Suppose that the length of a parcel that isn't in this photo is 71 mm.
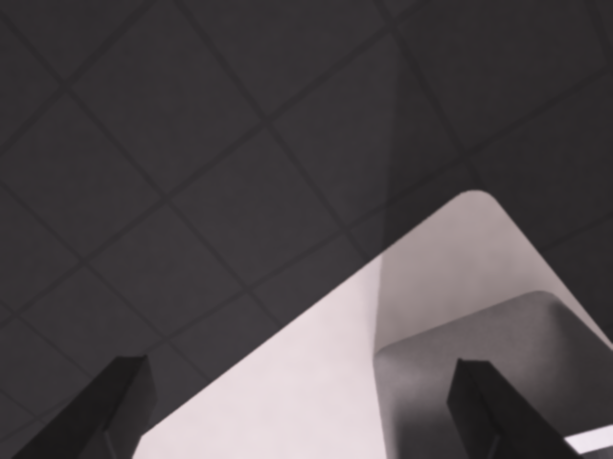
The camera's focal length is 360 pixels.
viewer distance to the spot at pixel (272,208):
139 mm.
